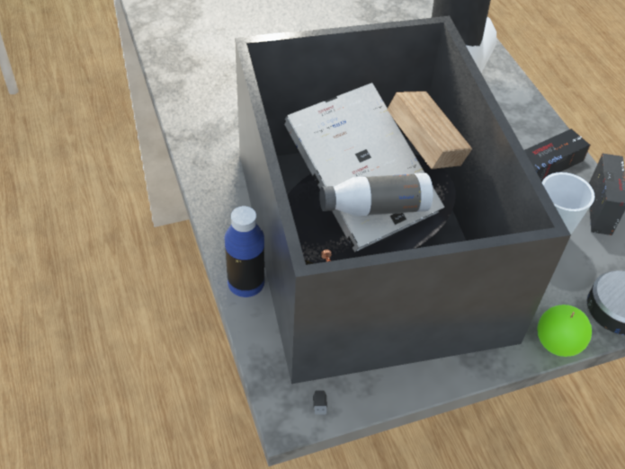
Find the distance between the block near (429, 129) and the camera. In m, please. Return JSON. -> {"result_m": 0.991}
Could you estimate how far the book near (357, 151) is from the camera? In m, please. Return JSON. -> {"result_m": 1.014}
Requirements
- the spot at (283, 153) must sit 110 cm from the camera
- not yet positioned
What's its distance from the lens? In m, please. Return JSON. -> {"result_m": 1.206}
